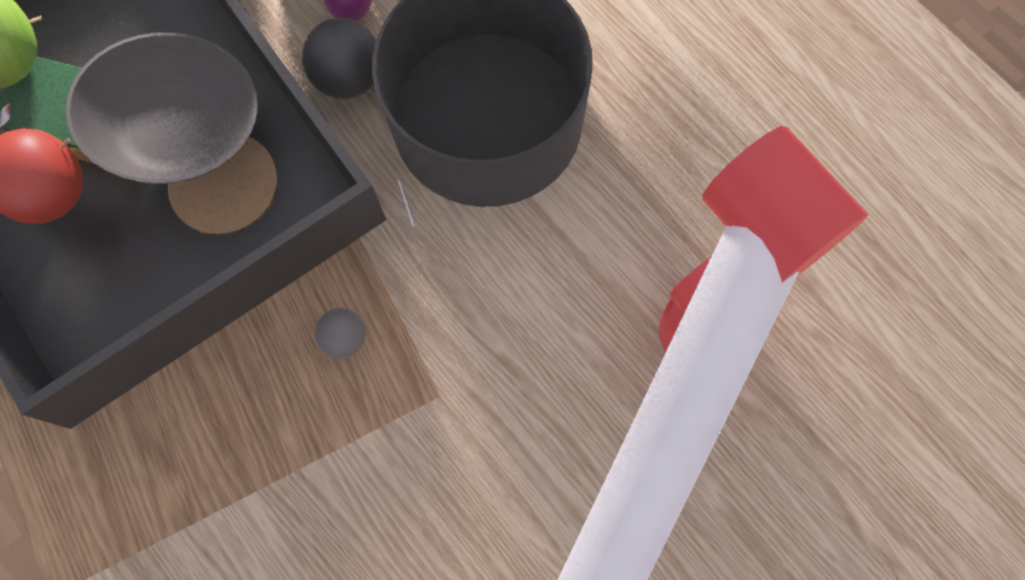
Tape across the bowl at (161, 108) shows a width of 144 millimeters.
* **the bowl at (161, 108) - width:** 144 millimeters.
